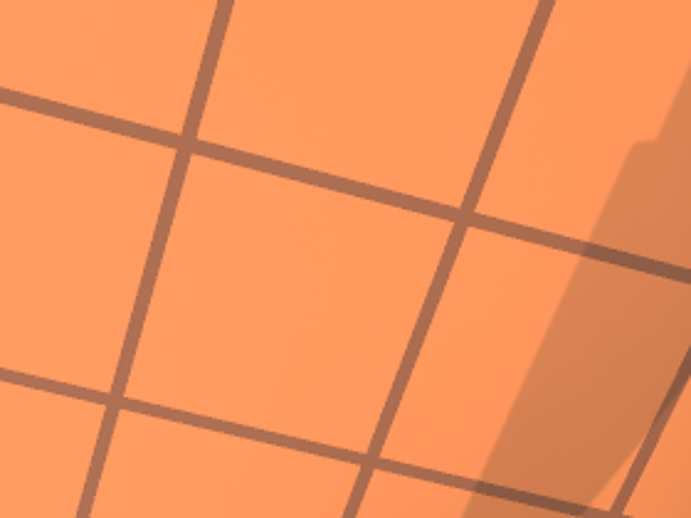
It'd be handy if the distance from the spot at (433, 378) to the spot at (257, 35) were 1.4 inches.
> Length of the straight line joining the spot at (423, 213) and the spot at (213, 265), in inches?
0.8 inches
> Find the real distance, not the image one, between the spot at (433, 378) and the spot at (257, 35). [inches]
1.6 inches
